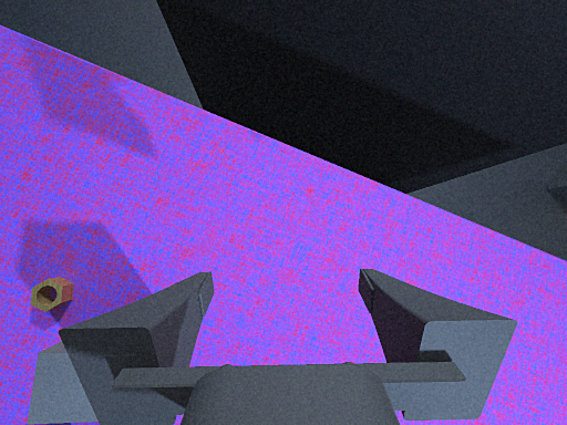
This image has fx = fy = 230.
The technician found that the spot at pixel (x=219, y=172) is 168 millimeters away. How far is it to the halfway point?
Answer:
84 millimeters.
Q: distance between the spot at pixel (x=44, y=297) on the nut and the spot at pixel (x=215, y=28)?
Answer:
~545 millimeters.
